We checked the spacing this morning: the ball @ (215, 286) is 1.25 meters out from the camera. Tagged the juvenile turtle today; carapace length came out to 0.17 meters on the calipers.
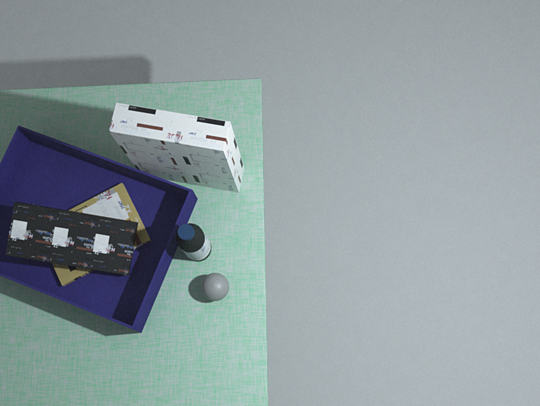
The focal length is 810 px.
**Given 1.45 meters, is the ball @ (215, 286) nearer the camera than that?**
Yes.

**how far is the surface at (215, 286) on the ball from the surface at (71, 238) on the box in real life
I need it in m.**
Roughly 0.24 meters.

